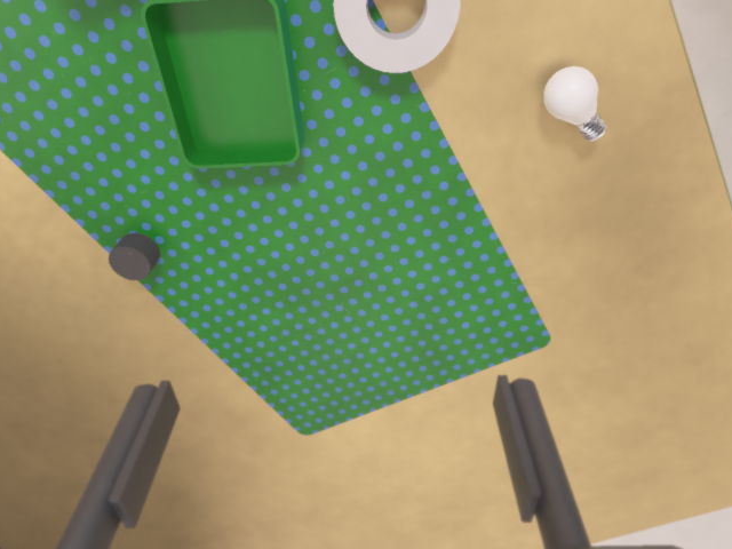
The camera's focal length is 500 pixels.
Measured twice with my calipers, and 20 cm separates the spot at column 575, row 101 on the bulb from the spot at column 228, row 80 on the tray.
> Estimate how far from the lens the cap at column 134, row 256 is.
35.4 cm
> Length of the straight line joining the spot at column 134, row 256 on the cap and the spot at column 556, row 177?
29.5 cm
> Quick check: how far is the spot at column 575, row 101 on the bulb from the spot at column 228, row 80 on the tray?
20 cm
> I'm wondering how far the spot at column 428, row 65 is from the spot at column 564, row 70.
7.6 cm
